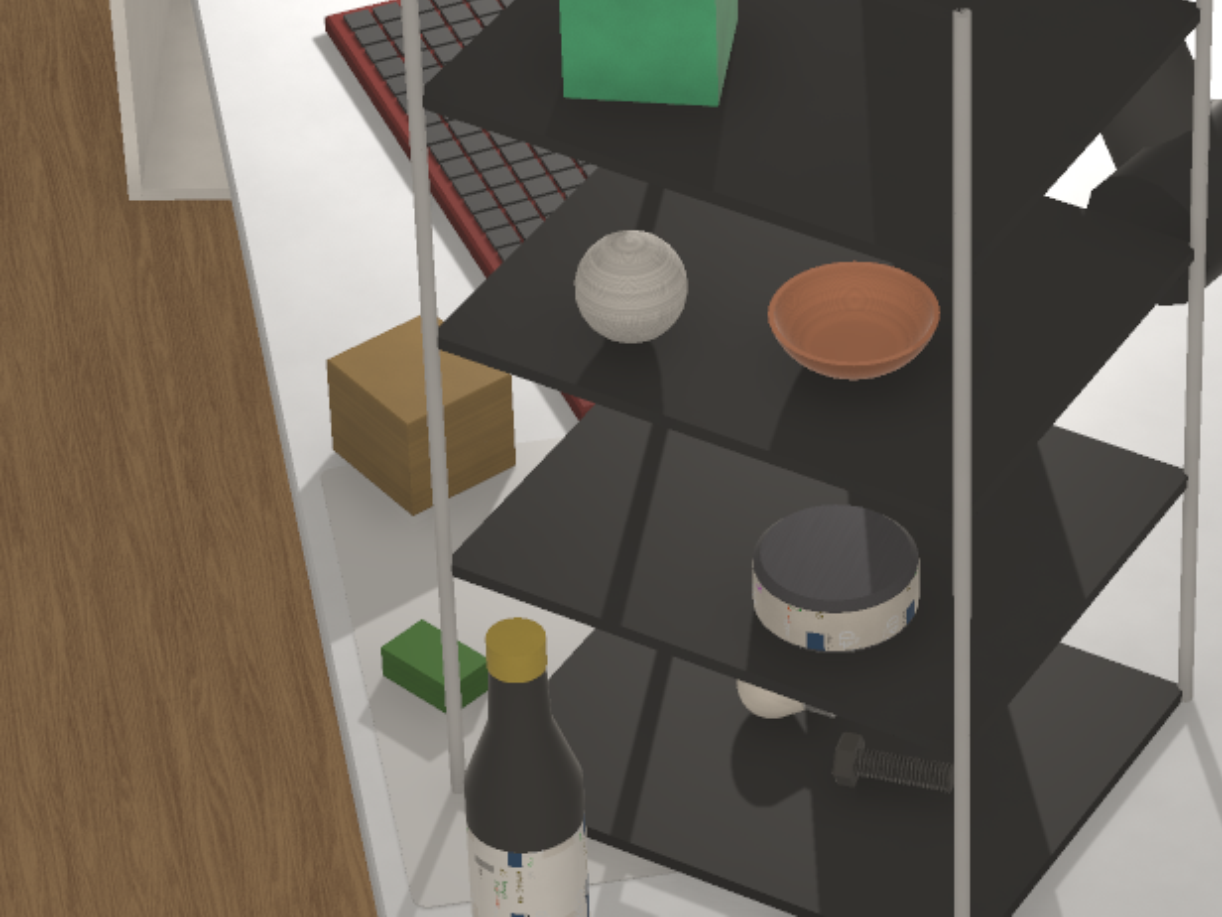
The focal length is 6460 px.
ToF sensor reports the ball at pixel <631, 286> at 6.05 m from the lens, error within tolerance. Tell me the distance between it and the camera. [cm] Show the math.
Distance: about 605.0 cm (given)
So the depth is 605.0 cm.
